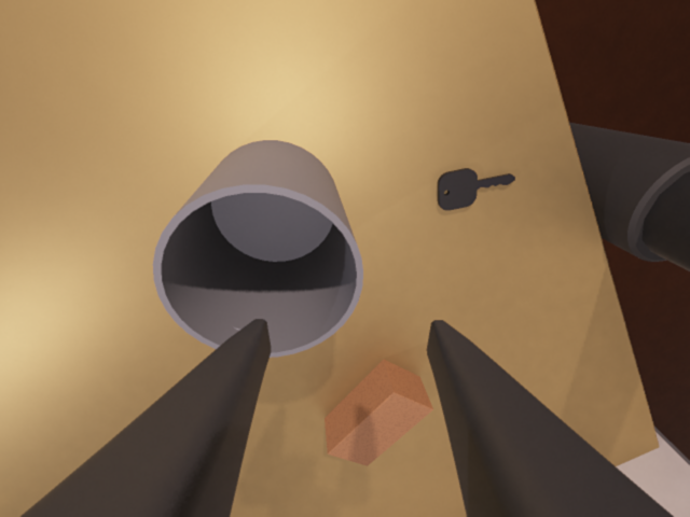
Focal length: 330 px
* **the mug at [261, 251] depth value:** 0.235 m
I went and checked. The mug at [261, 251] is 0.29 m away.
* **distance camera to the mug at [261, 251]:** 0.29 m
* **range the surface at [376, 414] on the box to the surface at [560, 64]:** 1.144 m
